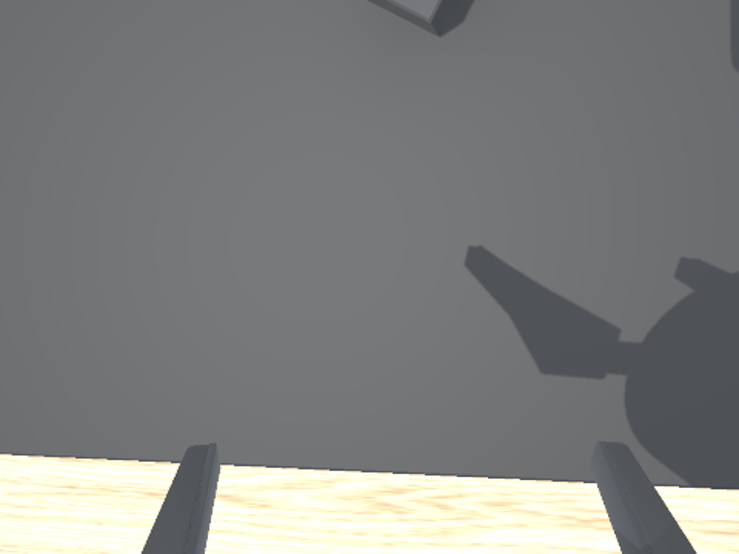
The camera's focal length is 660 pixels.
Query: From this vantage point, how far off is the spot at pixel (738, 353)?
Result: 228 millimeters.
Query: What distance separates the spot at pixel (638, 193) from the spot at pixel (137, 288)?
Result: 195 millimeters.
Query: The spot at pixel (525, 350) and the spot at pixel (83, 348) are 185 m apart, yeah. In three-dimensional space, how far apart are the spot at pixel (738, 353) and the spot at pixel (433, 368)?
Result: 104 millimeters.
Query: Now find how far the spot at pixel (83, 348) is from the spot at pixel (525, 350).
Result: About 185 millimeters, going by the photo. Is 185 m a typo?
